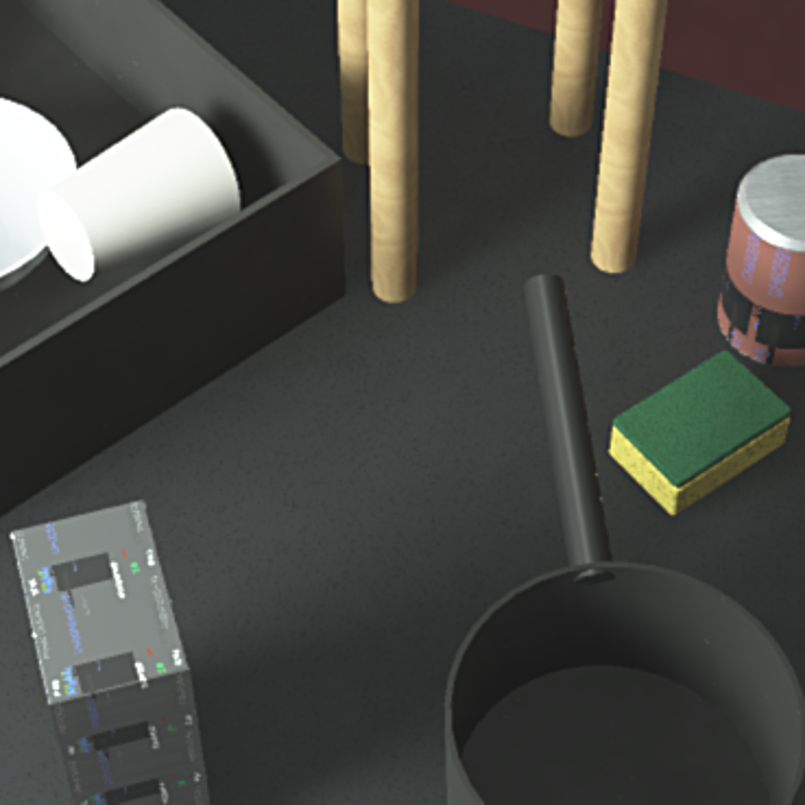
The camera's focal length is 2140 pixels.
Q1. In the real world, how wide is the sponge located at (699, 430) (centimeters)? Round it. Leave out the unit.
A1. 6

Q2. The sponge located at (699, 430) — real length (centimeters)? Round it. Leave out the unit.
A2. 9

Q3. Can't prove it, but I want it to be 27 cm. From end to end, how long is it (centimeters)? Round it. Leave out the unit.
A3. 9

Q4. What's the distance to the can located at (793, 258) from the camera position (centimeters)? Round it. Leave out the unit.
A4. 118

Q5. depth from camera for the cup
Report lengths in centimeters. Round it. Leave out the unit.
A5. 123

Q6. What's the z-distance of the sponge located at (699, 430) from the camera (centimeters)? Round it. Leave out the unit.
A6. 119

